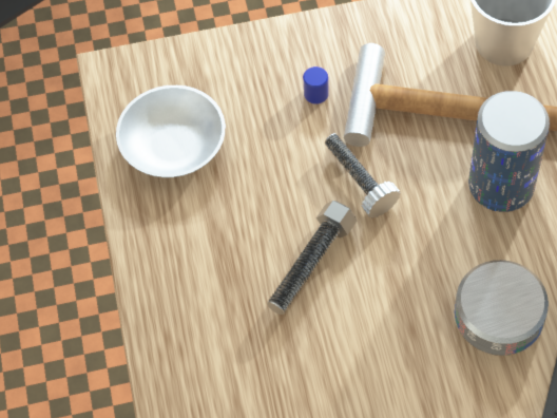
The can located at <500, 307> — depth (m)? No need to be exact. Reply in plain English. Maybe 1.2 m.
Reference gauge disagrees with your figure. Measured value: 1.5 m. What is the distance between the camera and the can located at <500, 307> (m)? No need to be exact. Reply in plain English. No need to estimate: it's 1.5 m.
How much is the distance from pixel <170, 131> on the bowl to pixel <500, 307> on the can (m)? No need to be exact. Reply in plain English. Straight line: 0.5 m.
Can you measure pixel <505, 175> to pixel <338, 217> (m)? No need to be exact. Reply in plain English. 0.2 m
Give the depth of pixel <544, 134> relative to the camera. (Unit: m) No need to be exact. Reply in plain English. The camera is 1.5 m from pixel <544, 134>.
